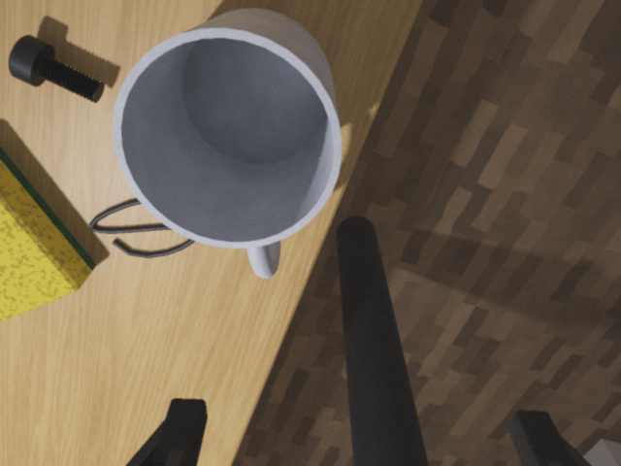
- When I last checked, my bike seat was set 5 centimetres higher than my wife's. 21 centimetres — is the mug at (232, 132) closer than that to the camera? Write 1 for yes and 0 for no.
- 0
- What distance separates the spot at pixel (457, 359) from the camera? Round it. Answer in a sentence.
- The scene depth at the spot at pixel (457, 359) is 124 centimetres.
